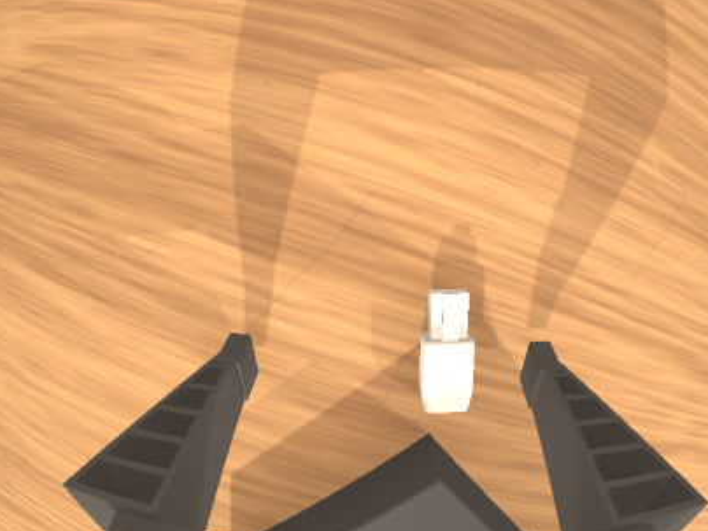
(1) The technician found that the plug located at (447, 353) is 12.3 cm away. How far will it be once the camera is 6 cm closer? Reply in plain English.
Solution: That comes to 6.3 cm.
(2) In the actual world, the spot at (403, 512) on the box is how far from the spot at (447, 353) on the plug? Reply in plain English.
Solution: I get 5.4 cm.
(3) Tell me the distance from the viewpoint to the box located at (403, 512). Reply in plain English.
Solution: The depth is 11.4 cm.
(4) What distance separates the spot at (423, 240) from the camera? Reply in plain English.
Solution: The camera is 13.2 cm from the spot at (423, 240).
